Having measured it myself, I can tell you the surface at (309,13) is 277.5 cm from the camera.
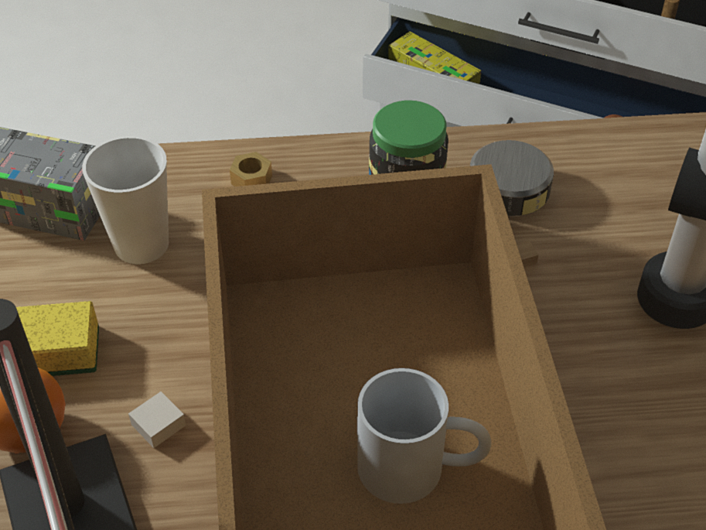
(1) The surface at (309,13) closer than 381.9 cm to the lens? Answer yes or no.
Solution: Yes.
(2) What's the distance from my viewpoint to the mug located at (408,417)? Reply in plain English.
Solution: The camera is separated from the mug located at (408,417) by 90.2 cm.
